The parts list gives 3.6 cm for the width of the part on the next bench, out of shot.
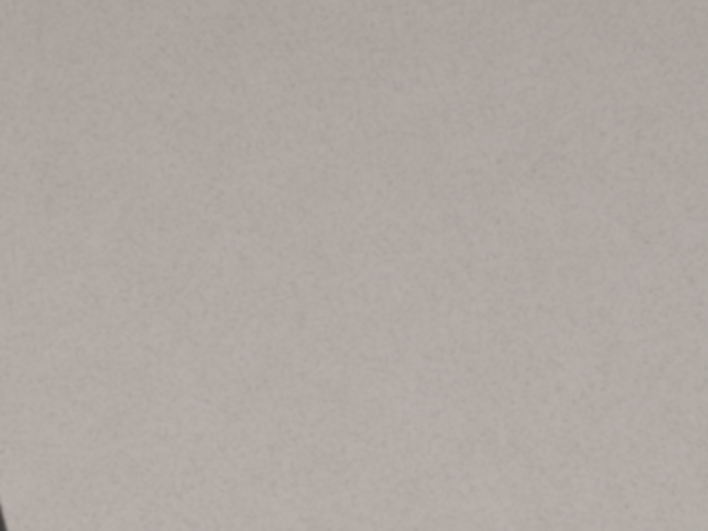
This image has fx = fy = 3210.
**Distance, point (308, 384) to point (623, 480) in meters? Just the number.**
0.25

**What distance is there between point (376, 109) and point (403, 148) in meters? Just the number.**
0.06

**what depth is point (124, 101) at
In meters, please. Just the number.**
2.61

